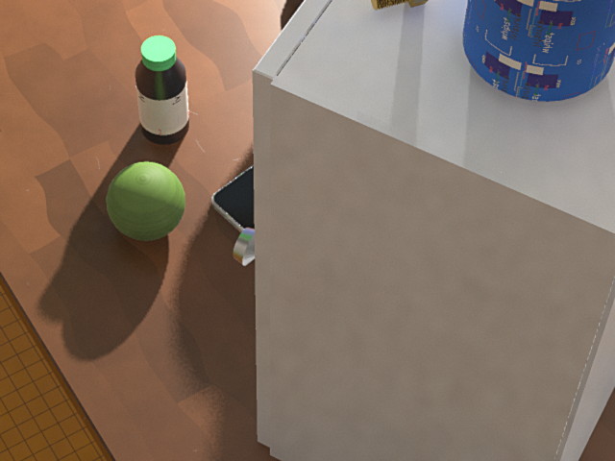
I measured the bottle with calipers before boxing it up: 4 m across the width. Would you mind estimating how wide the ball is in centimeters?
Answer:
7 centimeters
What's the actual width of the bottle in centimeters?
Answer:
4 m can't be right. It looks like about 4 centimeters.
